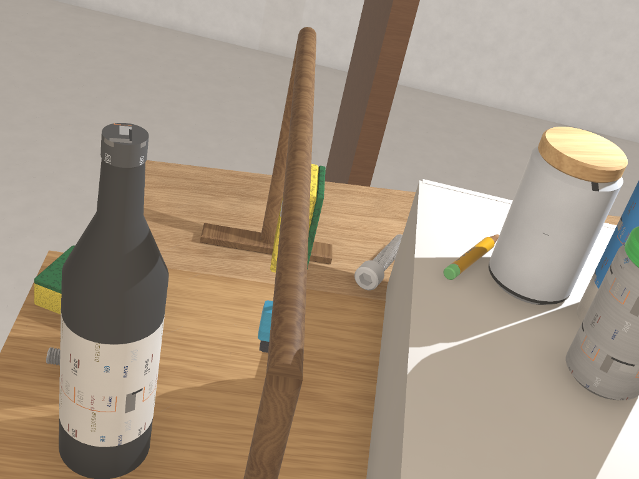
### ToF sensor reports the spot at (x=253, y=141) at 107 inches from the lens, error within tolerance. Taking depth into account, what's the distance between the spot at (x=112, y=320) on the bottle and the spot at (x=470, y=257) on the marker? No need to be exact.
About 12 inches

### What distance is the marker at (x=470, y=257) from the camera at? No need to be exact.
About 26 inches

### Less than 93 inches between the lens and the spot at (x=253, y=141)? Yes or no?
No

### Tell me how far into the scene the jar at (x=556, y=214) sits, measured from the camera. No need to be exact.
About 24 inches

